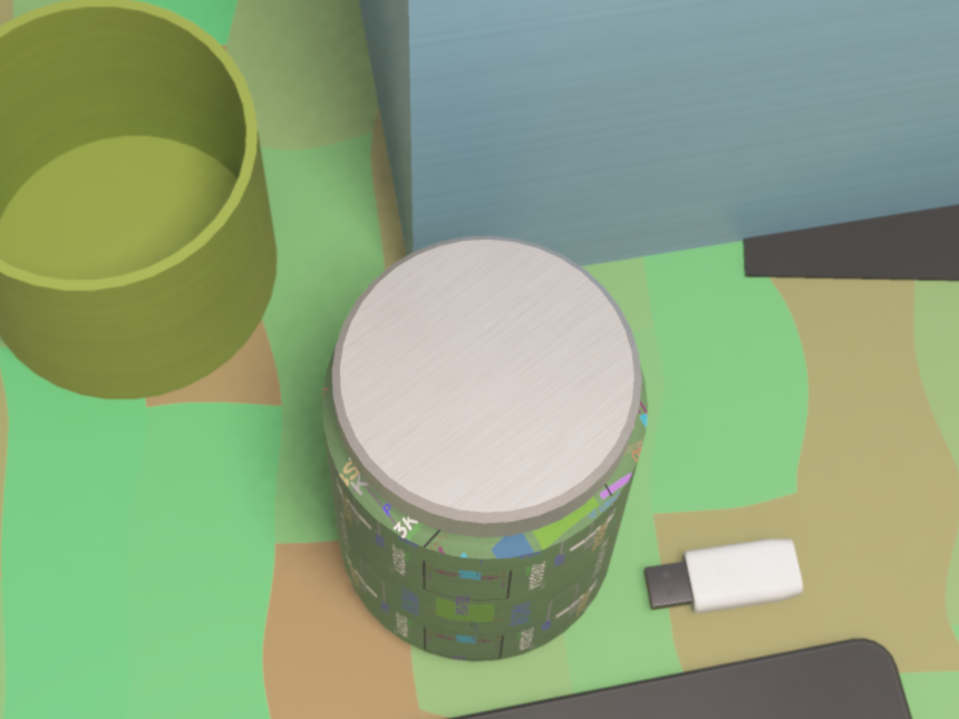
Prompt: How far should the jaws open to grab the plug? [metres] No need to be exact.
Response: about 0.02 m

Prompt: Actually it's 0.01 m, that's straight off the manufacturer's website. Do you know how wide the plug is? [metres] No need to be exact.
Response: 0.01 m

